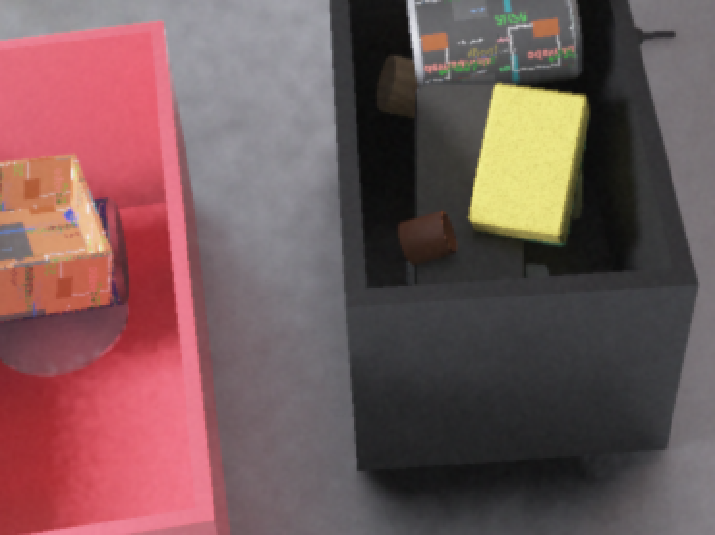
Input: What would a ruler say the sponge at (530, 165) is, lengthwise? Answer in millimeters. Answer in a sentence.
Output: The overall length of the sponge at (530, 165) works out to 94 millimeters.
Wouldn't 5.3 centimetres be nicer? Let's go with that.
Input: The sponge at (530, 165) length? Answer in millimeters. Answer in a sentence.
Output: Along its longest axis, the sponge at (530, 165) measures 94 millimeters.
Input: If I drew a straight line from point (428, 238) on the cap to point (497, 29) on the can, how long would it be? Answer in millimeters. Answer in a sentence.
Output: The vector from point (428, 238) on the cap to point (497, 29) on the can has a length of 151 millimeters.
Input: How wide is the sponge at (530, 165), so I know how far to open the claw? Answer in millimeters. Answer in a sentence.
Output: The width of the sponge at (530, 165) is 61 millimeters.
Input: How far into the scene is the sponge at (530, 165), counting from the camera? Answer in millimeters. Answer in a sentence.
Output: Along the camera's viewing axis, the sponge at (530, 165) is 980 millimeters out.
